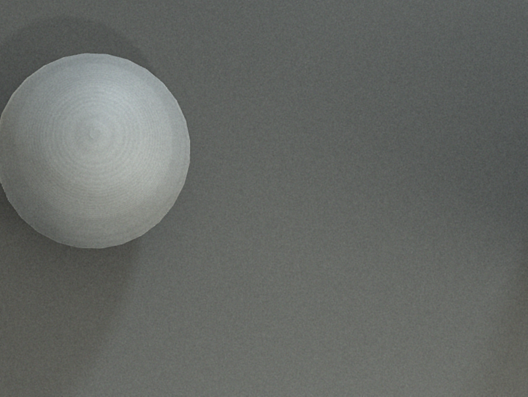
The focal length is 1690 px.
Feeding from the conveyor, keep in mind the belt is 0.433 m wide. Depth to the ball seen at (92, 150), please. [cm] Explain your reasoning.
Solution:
Actual size ≈ 3.9 cm
Opposite edges: (6, 106), (178, 195)
Size in pixels = √((178 - 6)² + (195 - 106)²) = 194 px
Depth = focal length × actual size / size in pixels = 1690 × 3.9 / 194 = 34.0 cm
